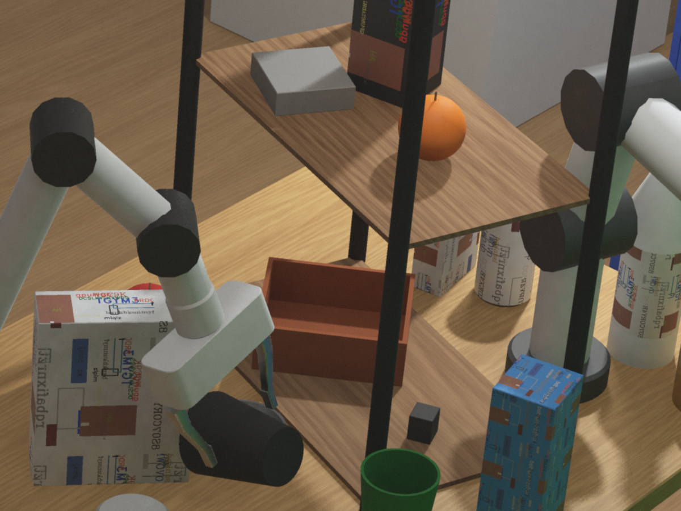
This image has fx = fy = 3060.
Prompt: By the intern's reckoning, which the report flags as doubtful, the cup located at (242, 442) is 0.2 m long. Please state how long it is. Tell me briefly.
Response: The span of the cup located at (242, 442) along its longest direction is 0.11 m.

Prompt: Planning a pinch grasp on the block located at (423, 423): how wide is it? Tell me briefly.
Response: Width-wise, the block located at (423, 423) comes in at 0.03 m.

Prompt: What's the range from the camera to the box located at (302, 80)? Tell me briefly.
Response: The range from the camera to the box located at (302, 80) is 3.18 m.

